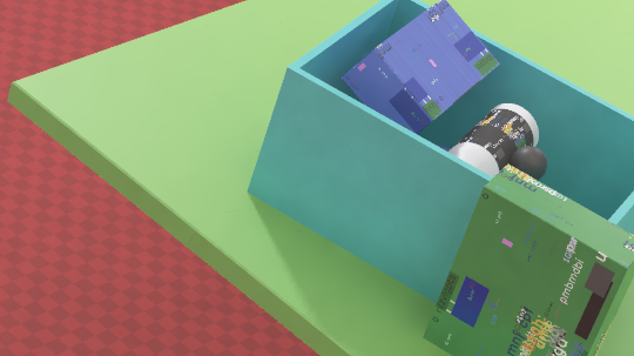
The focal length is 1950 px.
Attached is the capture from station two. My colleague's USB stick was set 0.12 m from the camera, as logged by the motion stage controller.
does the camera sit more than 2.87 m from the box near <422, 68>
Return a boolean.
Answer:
false
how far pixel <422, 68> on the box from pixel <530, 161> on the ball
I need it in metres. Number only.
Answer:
0.15
